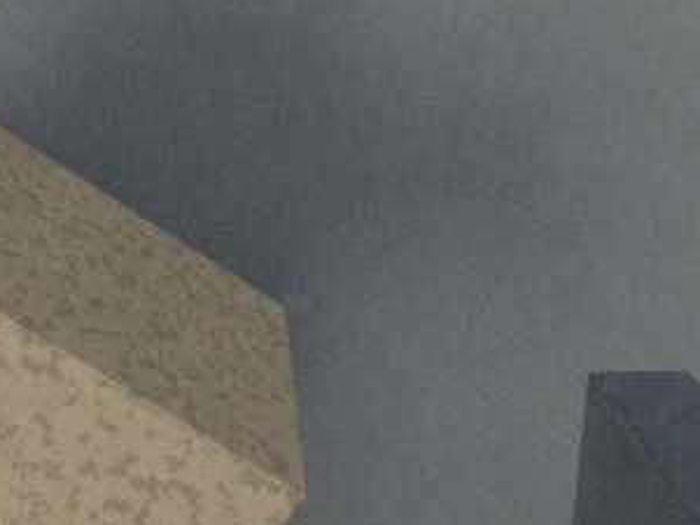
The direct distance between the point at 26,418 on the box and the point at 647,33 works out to 114 millimetres.
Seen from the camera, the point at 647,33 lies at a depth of 191 millimetres.
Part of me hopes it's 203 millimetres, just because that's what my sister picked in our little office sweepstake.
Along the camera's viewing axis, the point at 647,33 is 191 millimetres out.
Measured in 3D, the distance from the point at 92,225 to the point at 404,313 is 59 millimetres.
